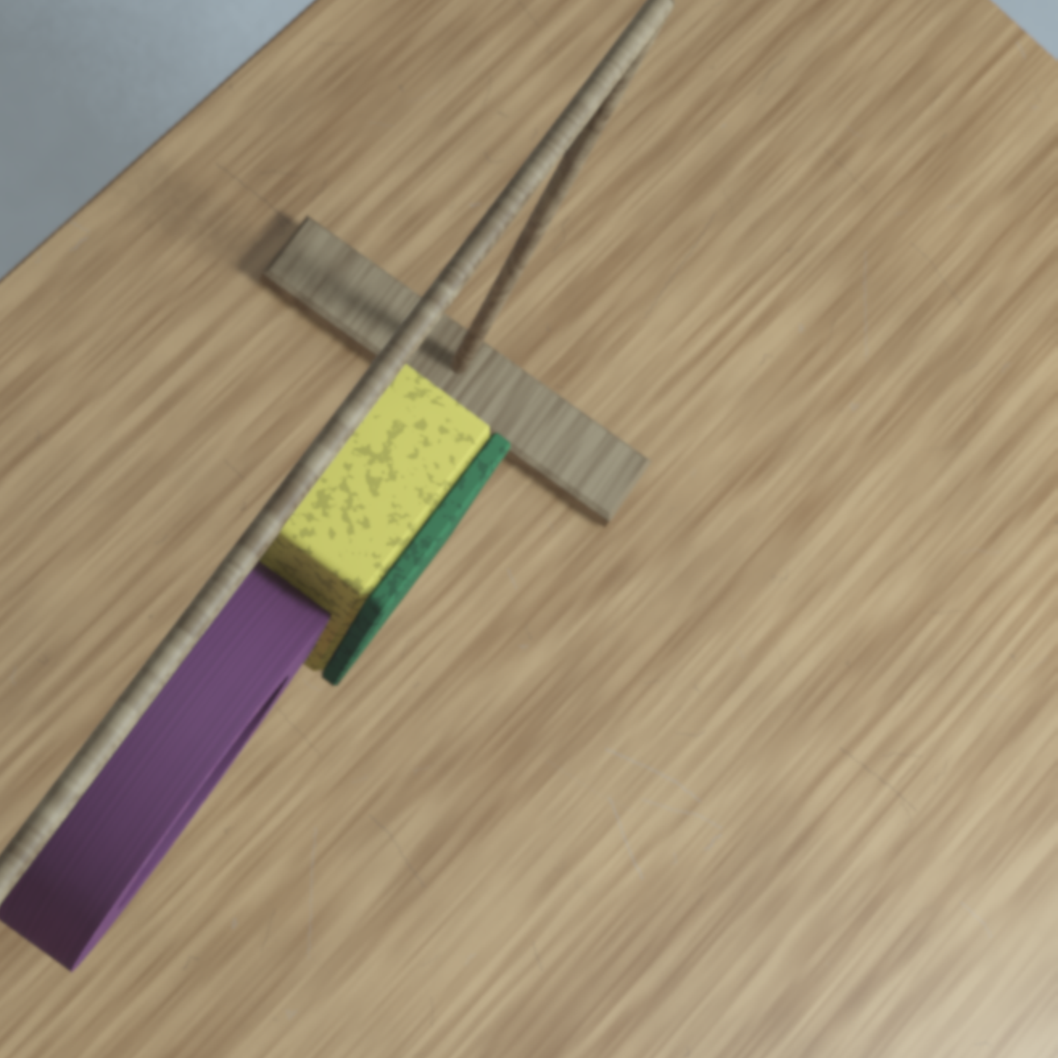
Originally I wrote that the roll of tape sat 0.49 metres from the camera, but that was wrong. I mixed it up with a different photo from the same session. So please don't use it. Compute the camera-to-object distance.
The camera sees the roll of tape at a depth of 0.601 metres.
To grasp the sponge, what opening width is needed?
For the sponge, the width is 0.035 metres.
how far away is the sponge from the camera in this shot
Seen from the camera, the sponge lies at a depth of 0.634 metres.
